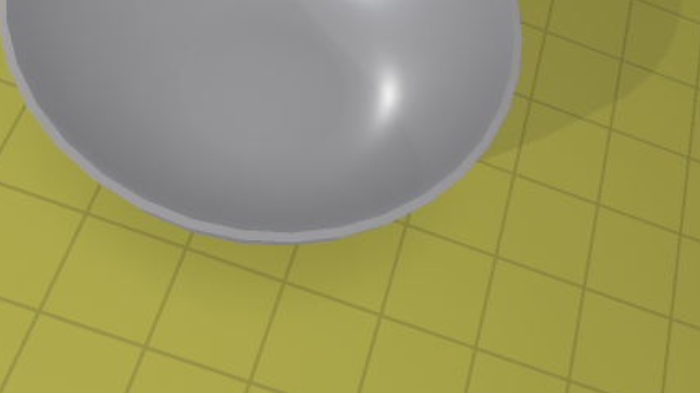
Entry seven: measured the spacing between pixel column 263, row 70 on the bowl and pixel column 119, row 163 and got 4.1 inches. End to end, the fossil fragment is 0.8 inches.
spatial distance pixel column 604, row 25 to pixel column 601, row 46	0.7 inches
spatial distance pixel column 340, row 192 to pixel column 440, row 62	3.4 inches
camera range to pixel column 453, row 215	13.6 inches
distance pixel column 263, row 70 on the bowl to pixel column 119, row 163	4.1 inches
